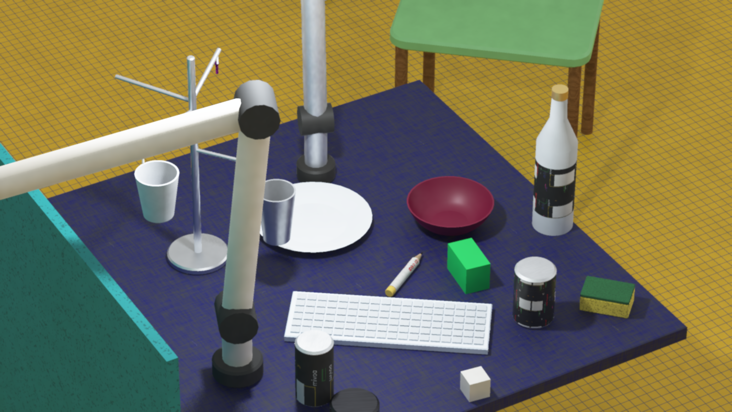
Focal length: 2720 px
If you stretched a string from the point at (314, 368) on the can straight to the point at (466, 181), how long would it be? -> Estimated: 2.2 feet.
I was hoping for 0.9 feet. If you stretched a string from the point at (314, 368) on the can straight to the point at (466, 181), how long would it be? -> The distance is about 2.2 feet.
